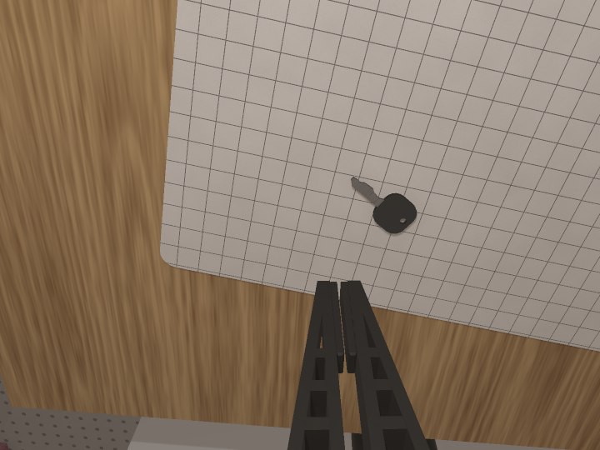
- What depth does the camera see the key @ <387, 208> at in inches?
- roughly 10.6 inches
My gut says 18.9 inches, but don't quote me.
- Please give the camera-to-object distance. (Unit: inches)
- roughly 10.6 inches
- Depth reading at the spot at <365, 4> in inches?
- roughly 8.7 inches
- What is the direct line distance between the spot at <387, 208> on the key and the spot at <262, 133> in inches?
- roughly 3.4 inches
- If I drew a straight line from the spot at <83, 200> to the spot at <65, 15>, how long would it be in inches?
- roughly 4.2 inches
